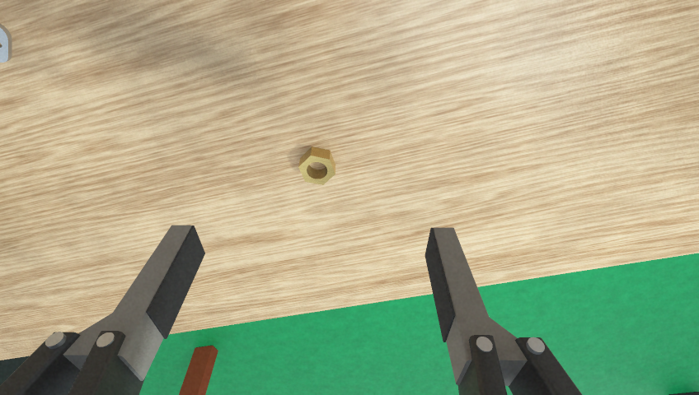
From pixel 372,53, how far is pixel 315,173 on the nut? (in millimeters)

102

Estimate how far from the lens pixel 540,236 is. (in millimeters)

336

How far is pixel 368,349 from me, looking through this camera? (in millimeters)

1839

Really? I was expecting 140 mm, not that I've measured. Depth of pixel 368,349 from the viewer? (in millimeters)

1839

